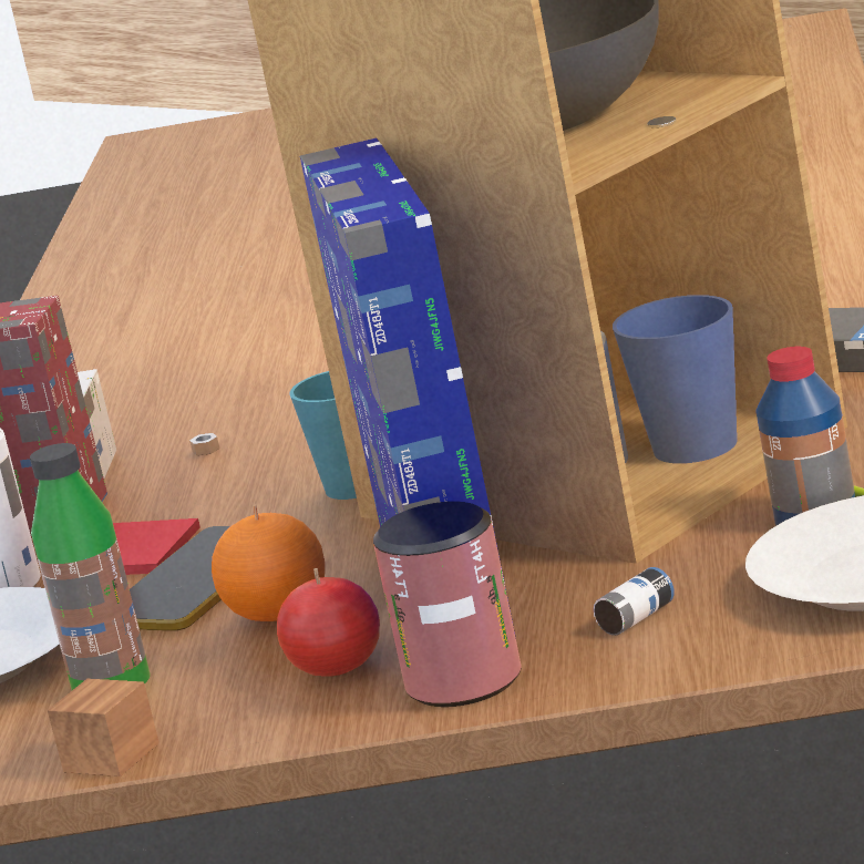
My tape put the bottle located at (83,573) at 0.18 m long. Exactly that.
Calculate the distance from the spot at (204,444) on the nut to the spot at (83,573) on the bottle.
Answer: ~0.5 m
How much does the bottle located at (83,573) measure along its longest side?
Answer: 0.18 m
